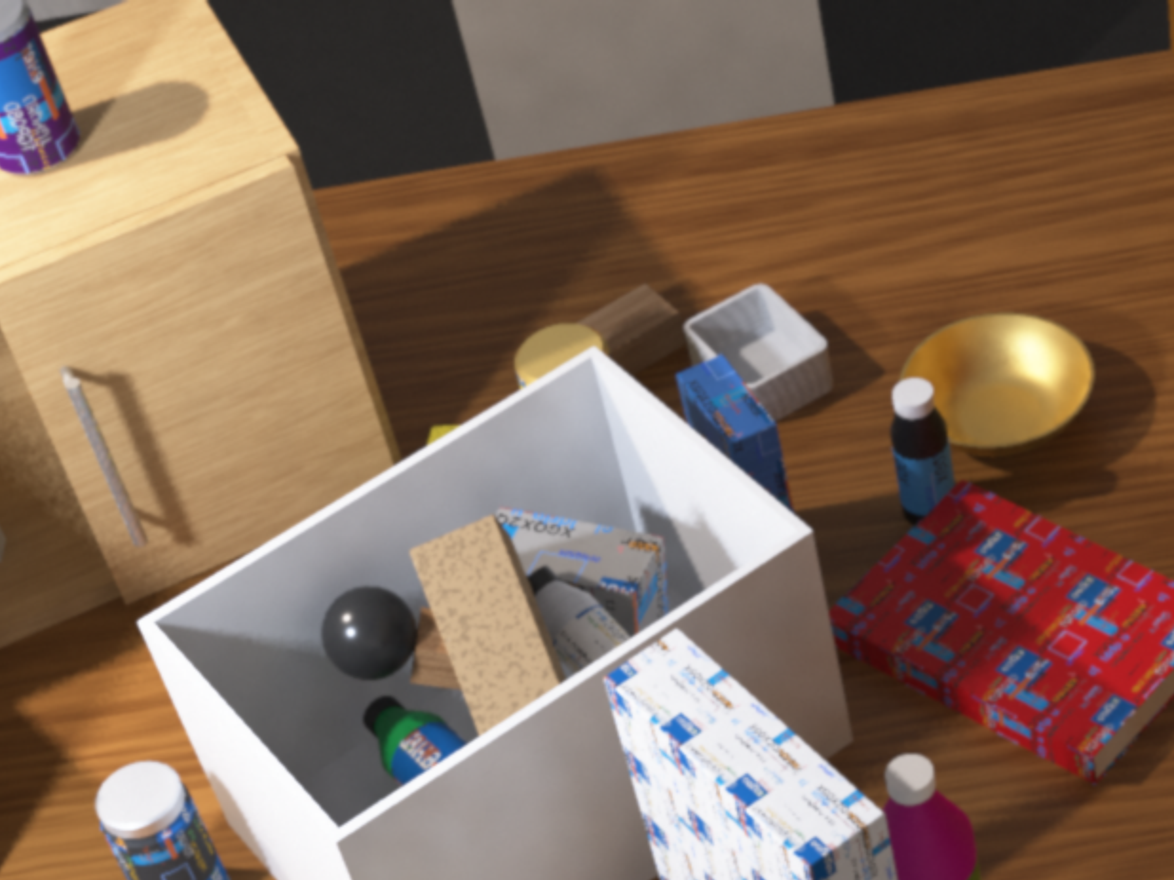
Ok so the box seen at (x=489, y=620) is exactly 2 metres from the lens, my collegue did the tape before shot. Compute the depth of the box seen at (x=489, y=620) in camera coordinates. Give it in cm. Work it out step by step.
Distance from the camera ≈ 200.0 cm (your figure)
So the depth is 200.0 cm.
